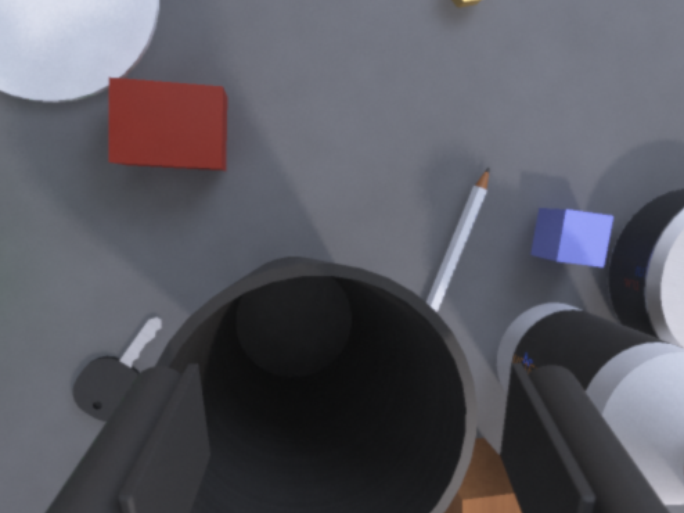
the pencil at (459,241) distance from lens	24 centimeters
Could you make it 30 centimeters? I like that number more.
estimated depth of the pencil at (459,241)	24 centimeters
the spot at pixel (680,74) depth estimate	25 centimeters
